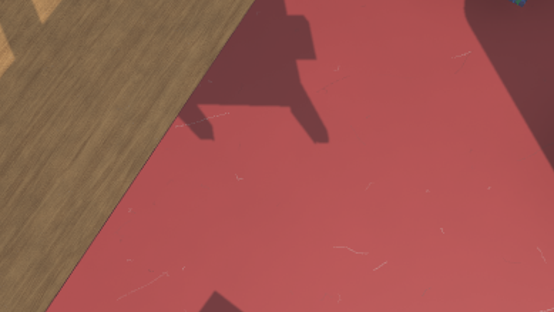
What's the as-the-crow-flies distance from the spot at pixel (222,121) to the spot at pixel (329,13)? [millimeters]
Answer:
Roughly 84 mm.
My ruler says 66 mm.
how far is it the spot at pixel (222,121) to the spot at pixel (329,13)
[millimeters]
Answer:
I'll go with the given 66 mm.
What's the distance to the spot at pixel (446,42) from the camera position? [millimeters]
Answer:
Depth: 162 mm.
